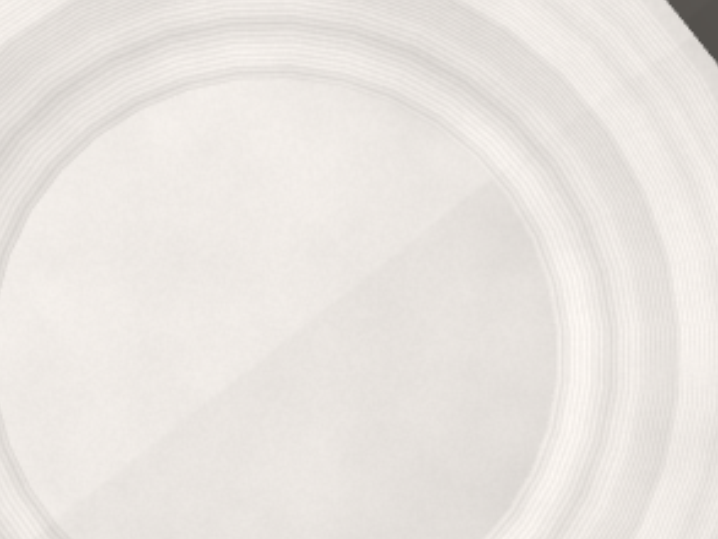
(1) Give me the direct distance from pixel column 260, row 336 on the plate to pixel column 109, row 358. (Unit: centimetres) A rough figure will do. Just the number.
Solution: 3
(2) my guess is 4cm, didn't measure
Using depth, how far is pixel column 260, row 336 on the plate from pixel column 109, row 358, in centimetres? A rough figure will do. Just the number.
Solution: 3
